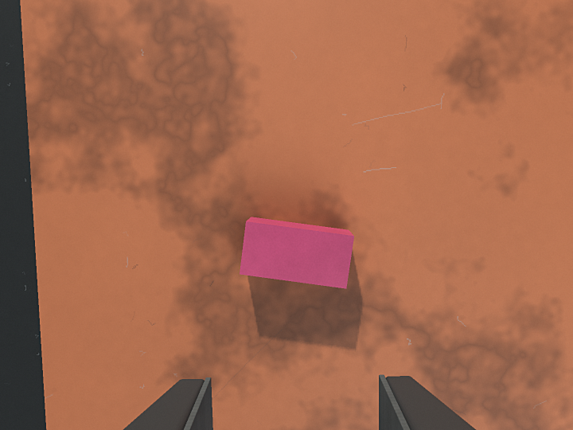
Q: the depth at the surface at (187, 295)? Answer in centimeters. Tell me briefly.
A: The depth is 22.5 cm.
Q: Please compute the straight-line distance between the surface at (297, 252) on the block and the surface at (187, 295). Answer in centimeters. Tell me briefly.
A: Roughly 7.2 cm.
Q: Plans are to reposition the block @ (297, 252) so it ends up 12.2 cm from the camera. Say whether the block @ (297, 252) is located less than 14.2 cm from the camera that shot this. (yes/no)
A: no
